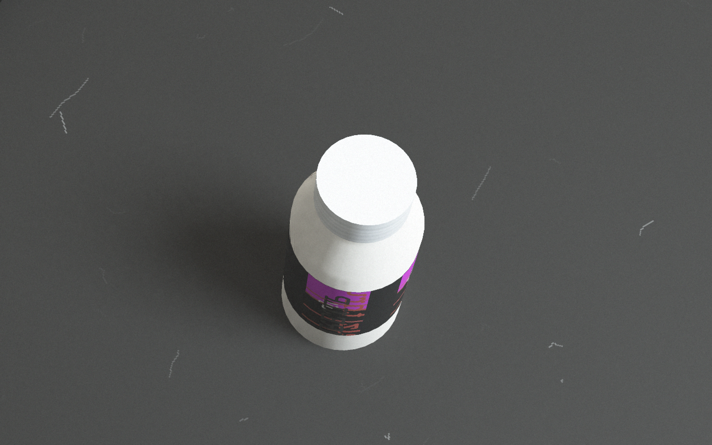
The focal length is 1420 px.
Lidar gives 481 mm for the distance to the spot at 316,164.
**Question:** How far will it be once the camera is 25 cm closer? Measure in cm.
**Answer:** 23.1 cm.

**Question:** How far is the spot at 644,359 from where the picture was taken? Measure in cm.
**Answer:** 46.3 cm.

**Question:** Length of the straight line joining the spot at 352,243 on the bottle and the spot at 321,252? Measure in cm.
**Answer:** 1.1 cm.

